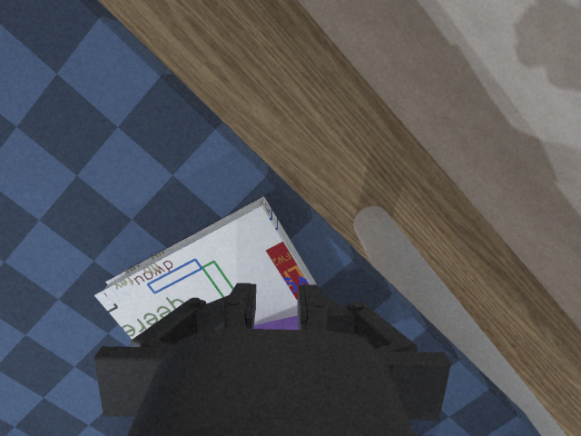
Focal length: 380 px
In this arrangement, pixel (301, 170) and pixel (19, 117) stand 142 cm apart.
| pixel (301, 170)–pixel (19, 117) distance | 142 cm |
